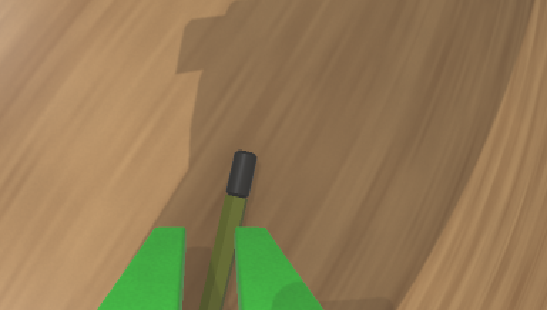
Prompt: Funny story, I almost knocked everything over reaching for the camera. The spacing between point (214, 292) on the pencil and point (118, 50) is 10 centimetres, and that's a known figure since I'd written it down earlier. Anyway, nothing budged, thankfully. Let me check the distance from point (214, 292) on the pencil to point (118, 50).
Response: 10 centimetres

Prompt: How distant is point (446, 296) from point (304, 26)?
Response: roughly 15.5 centimetres

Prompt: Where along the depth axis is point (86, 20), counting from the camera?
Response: roughly 14.6 centimetres

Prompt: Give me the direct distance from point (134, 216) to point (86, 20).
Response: roughly 7.9 centimetres

